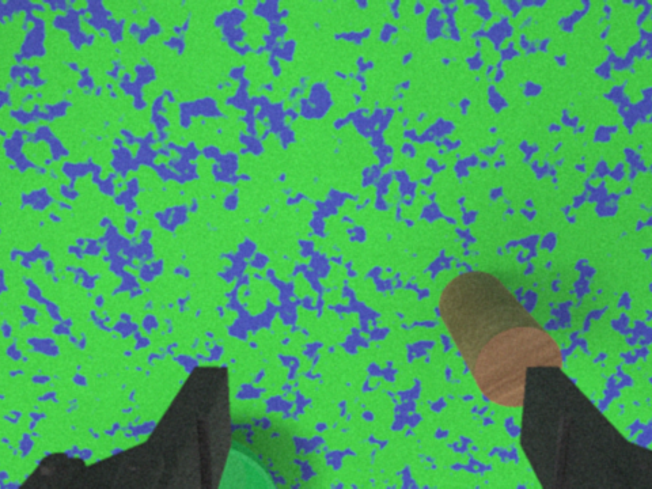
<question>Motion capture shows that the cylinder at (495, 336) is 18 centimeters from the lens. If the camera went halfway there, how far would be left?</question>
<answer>It works out to 9 centimeters.</answer>
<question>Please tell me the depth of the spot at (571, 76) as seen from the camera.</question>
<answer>21.1 centimeters from the camera.</answer>
